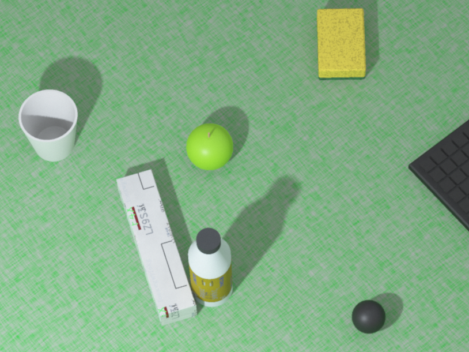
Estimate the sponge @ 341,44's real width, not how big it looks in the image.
6 centimeters
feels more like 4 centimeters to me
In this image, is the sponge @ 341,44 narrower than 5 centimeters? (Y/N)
N
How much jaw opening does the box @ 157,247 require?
5 centimeters
